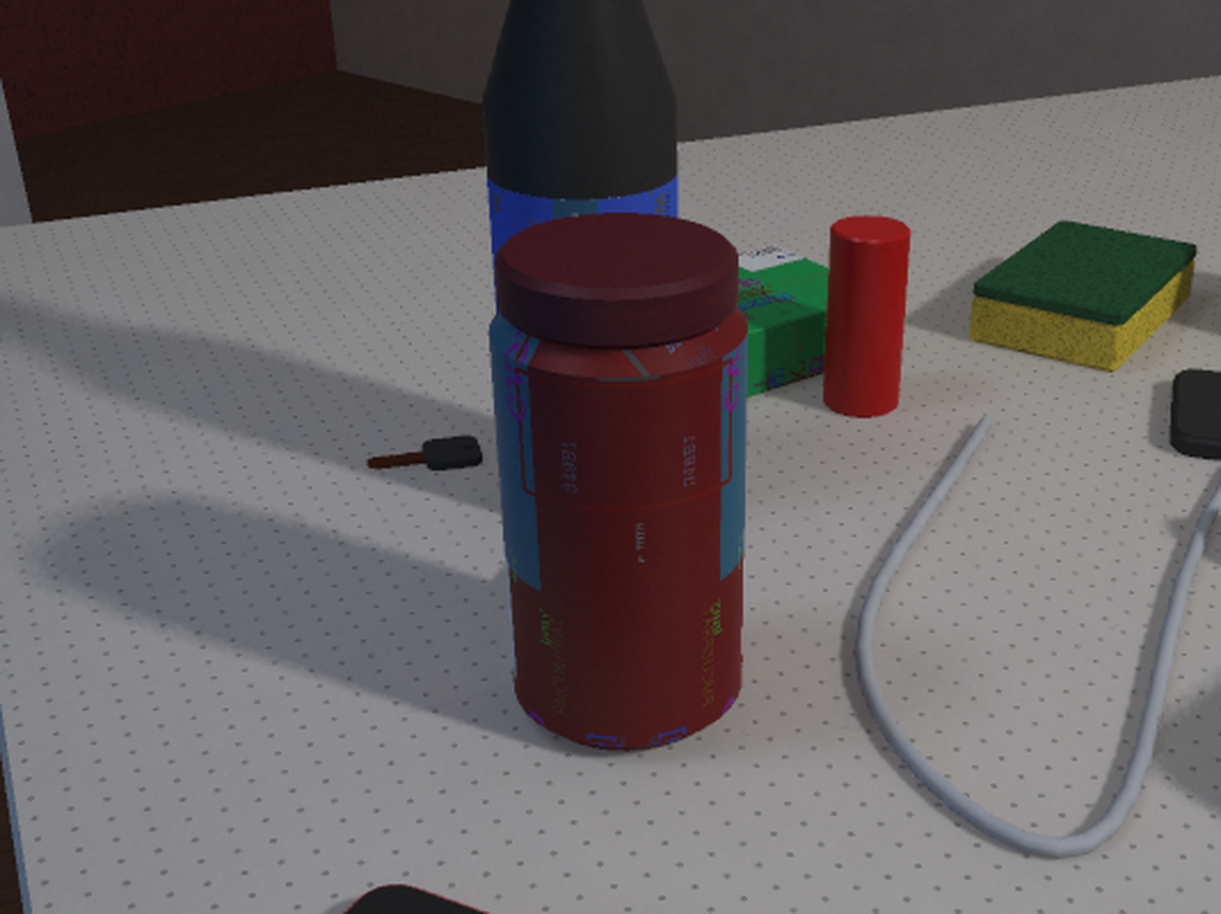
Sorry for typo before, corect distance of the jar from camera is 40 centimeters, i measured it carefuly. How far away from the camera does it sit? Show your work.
Depth = 40.0 cm (your figure)
There's nothing to calculate: the depth is 40.0 cm.
